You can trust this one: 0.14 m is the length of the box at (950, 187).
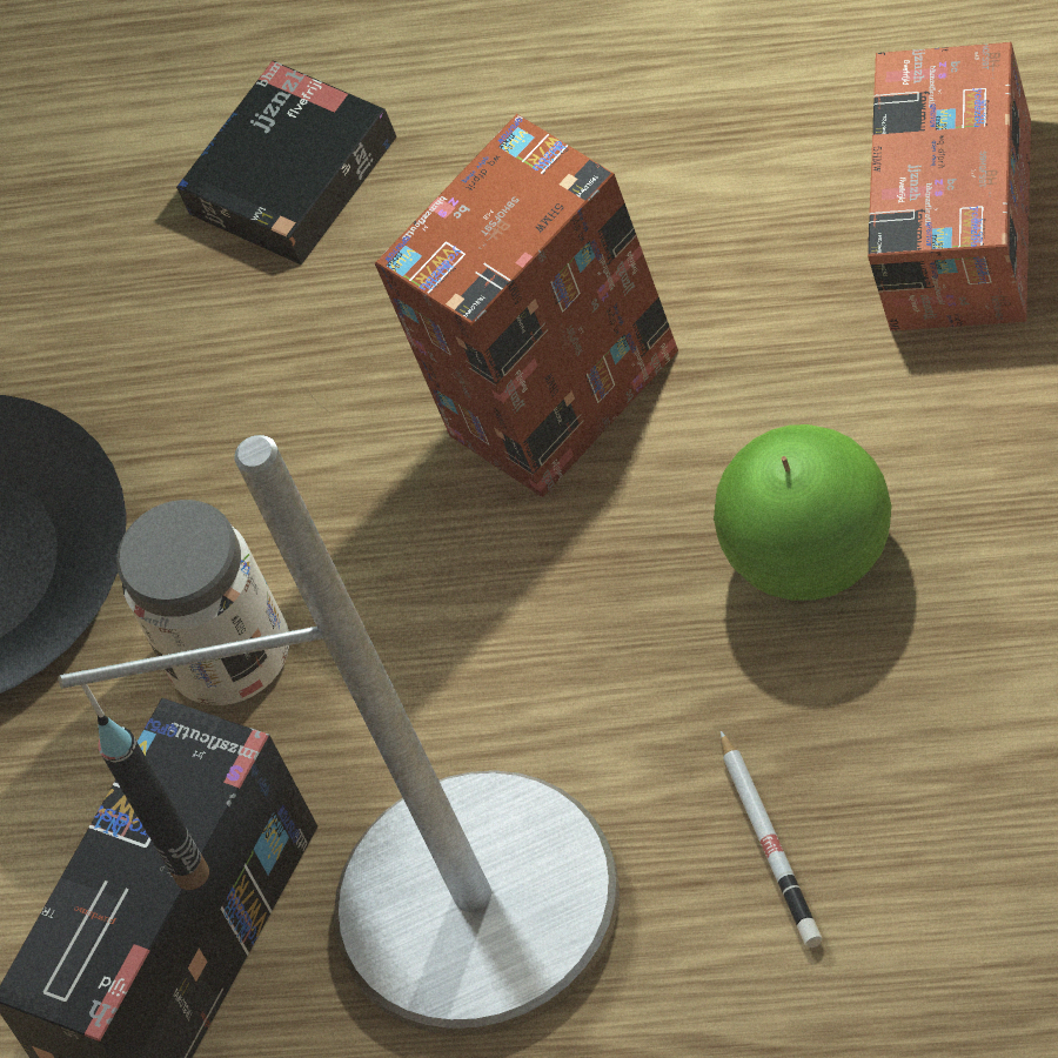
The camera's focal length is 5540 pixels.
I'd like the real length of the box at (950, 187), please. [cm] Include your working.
Real size = 14.0 cm (given)
No estimate is needed, so the answer is 14.0 cm.
